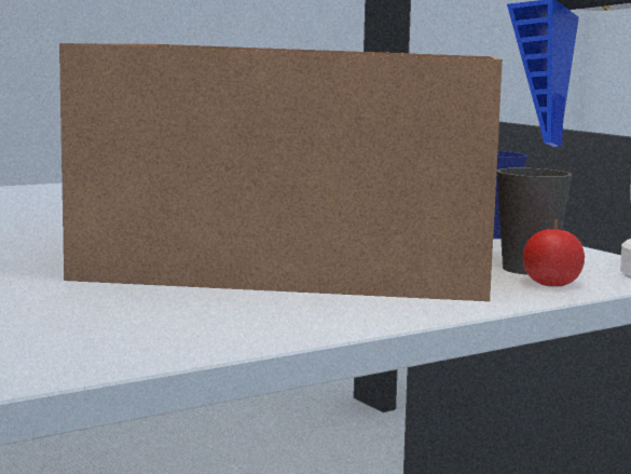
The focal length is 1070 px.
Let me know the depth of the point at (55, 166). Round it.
~4.25 m
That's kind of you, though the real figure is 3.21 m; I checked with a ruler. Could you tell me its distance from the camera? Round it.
3.21 m
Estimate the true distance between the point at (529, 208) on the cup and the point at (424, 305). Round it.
~0.14 m
